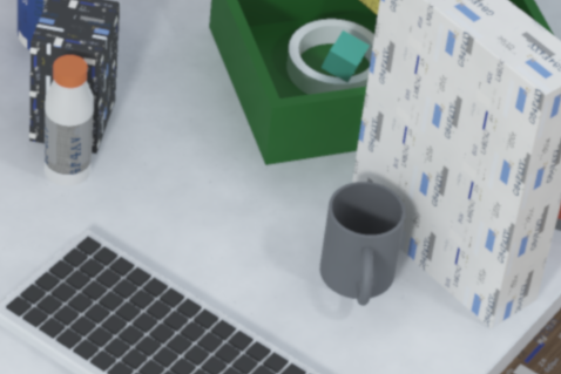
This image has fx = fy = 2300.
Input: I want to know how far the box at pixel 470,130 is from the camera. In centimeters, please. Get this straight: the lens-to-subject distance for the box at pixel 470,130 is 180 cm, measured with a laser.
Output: 180cm.
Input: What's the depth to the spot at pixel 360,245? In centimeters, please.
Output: About 186cm.
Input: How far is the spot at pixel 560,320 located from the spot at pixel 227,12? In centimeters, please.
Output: About 94cm.
